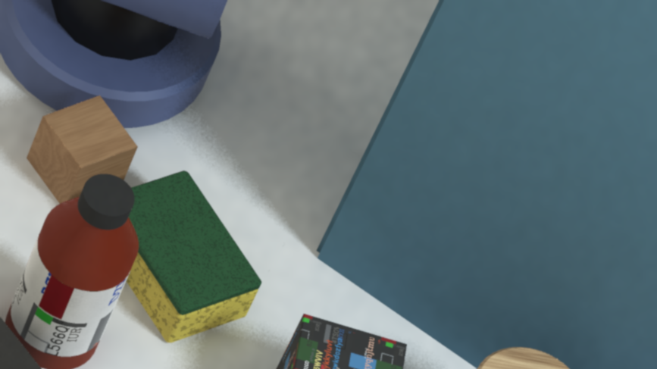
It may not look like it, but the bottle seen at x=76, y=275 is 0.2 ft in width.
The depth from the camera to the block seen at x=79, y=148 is 8.9 ft.
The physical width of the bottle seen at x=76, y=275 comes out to 0.2 ft.
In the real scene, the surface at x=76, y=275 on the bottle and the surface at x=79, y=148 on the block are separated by 0.5 ft, point to point.
